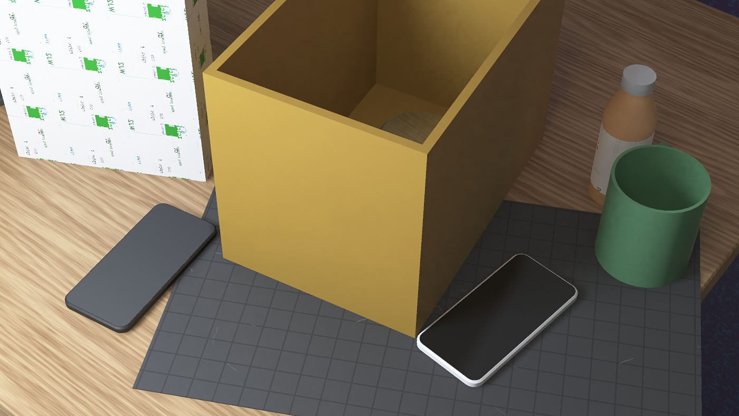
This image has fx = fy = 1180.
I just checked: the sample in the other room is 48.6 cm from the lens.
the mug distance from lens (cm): 102.9
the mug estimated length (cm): 13
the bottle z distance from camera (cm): 107.8
